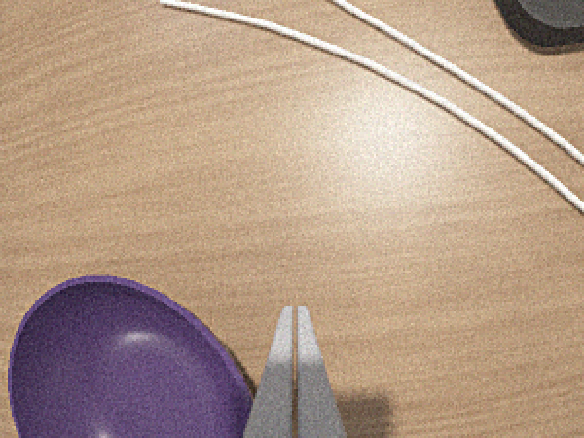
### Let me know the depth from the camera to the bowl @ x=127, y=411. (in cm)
20.6 cm

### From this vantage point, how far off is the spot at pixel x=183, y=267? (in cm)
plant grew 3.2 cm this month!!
21.3 cm

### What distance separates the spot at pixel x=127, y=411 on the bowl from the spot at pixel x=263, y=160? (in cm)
16.4 cm

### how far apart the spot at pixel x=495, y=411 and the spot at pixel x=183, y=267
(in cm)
18.3 cm

